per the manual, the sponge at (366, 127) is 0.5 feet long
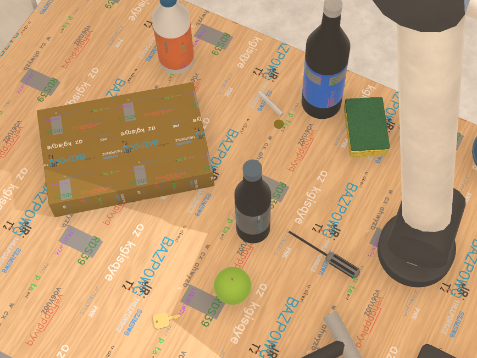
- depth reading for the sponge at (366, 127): 7.4 feet
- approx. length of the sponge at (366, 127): 0.5 feet
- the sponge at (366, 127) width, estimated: 0.3 feet
